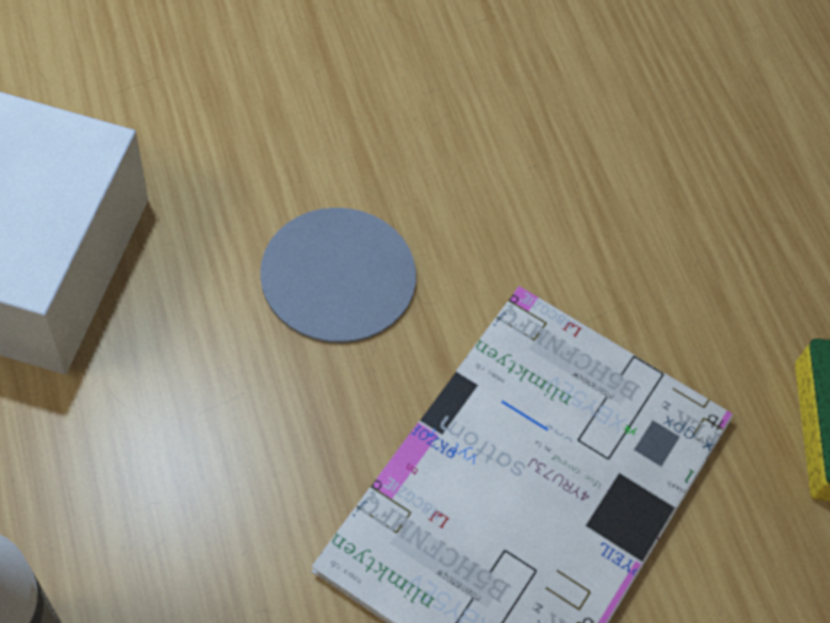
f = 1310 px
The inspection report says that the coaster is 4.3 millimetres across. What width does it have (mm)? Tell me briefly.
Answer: 4.3 millimetres can't be right. It looks like about 95 millimetres.
